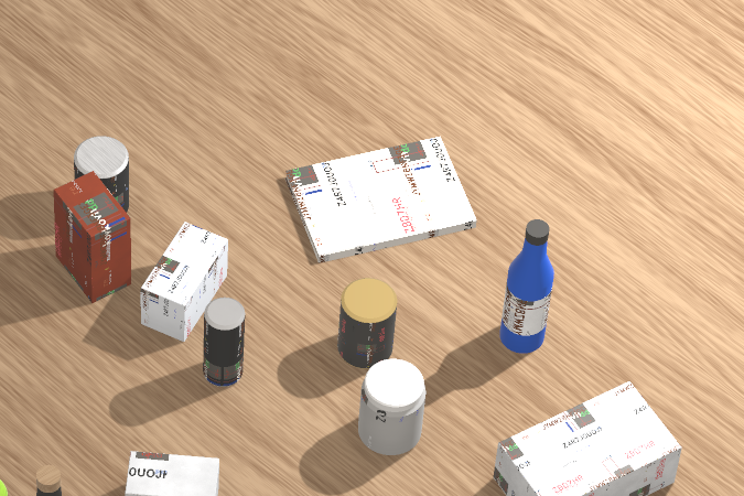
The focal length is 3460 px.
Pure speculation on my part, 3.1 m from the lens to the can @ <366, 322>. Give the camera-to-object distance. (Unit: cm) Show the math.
Real span ≈ 12.3 cm
Endpoints: (363, 367), (371, 278)
Apparent span = √((371 - 363)² + (367 - 278)²) = 89 px
Depth = focal length · real span / apparent span = 3460 · 12.3 / 89 = 478.2 cm
